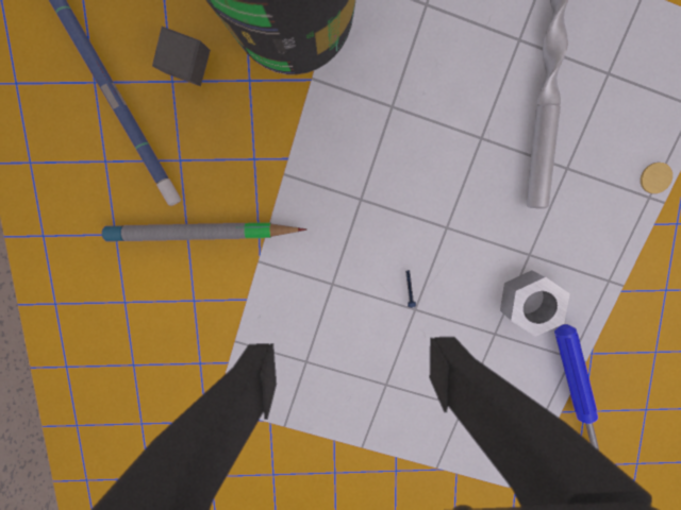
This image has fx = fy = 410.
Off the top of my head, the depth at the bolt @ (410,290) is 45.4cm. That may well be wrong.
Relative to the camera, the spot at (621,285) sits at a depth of 25.7cm.
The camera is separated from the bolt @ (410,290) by 25.1cm.
